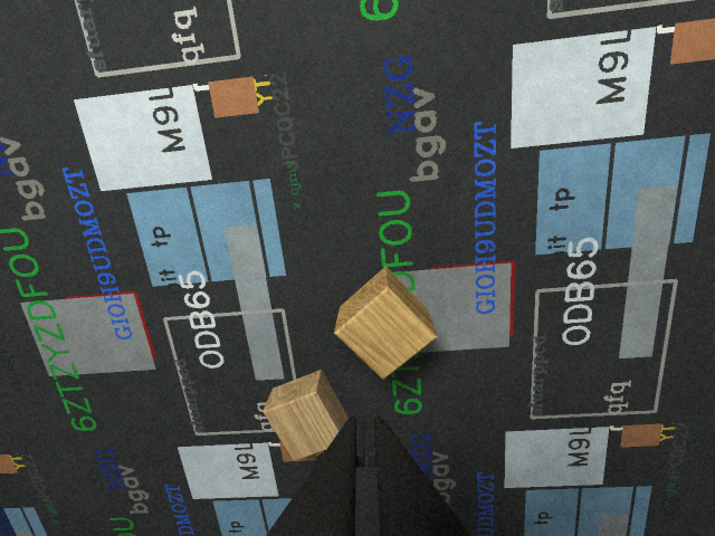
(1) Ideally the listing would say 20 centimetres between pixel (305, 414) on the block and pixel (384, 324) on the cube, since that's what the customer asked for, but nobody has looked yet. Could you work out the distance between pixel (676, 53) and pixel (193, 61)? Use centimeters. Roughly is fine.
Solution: 21 centimetres
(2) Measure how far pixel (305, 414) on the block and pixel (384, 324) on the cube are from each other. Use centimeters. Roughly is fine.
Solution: 7 centimetres
